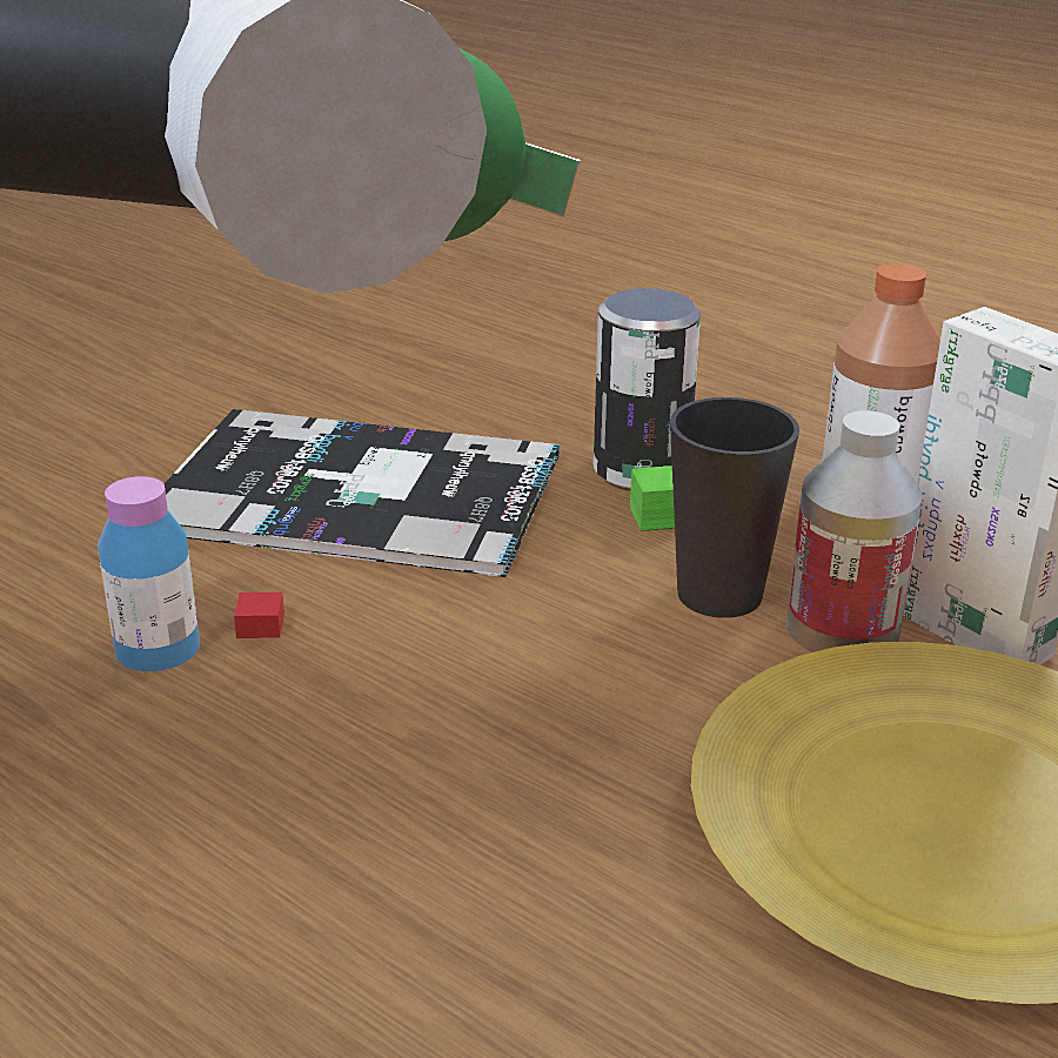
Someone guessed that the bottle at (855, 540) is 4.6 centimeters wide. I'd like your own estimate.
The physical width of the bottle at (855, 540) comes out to 6.3 centimeters.
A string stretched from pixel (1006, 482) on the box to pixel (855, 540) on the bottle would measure 8.4 centimeters.
